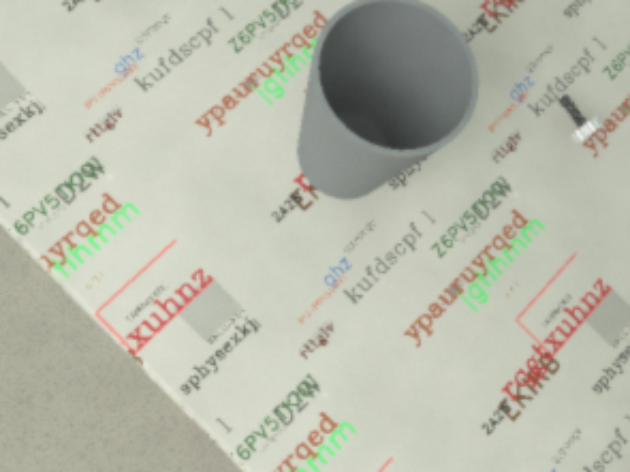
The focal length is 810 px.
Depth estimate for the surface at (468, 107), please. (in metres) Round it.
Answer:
0.35 metres
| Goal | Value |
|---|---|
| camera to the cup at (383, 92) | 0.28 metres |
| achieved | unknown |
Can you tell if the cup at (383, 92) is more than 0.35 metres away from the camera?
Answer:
Yep
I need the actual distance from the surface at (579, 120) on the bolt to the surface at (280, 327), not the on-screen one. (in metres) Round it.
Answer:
0.21 metres
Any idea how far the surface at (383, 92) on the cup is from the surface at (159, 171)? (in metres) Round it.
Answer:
0.12 metres
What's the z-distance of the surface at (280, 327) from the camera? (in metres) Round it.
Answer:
0.42 metres
